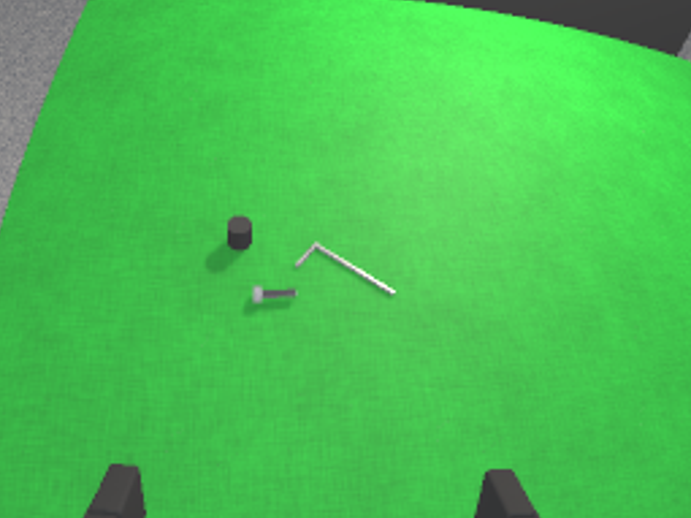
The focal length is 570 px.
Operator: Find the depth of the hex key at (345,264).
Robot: 42.8 centimetres
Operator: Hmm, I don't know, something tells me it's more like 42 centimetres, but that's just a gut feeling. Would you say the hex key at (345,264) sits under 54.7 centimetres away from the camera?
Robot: yes
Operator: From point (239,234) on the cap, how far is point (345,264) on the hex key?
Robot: 8.2 centimetres
